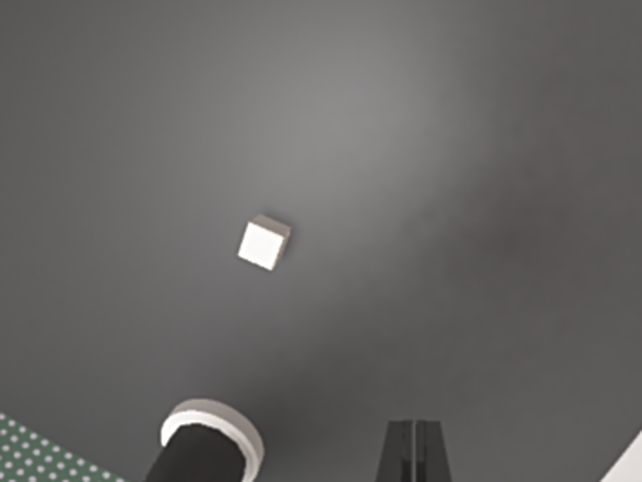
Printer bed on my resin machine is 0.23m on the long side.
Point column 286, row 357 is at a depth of 0.349m.
